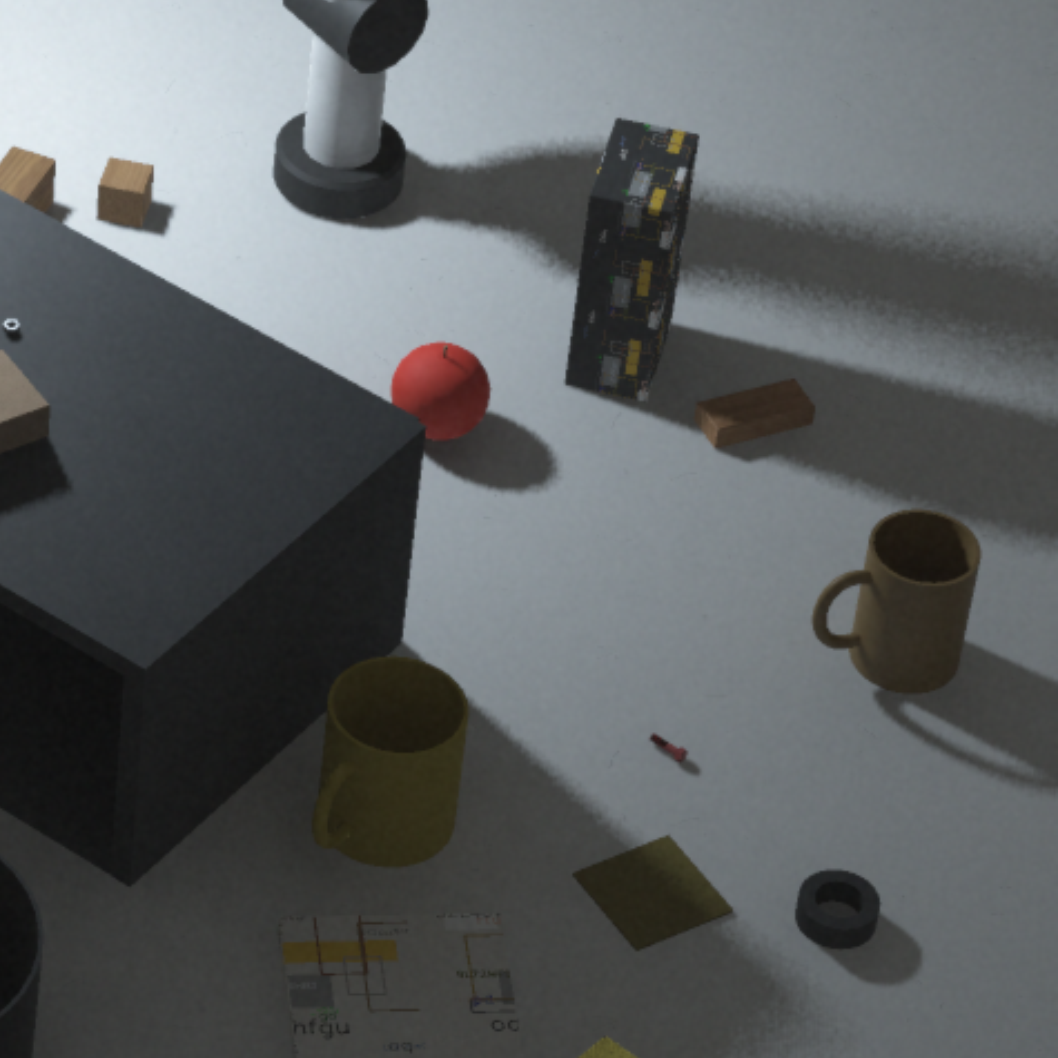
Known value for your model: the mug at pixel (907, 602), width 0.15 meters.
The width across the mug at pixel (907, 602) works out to 0.15 meters.
